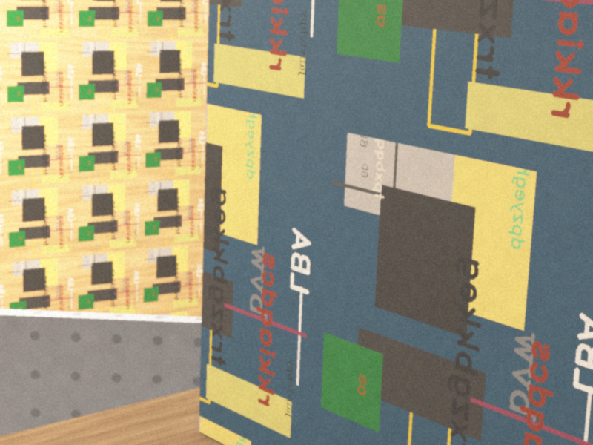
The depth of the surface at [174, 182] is 302 cm.
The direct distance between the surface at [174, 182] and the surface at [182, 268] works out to 21 cm.
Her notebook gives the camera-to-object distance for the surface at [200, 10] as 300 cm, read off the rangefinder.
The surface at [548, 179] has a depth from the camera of 36 cm.
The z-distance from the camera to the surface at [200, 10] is 300 cm.
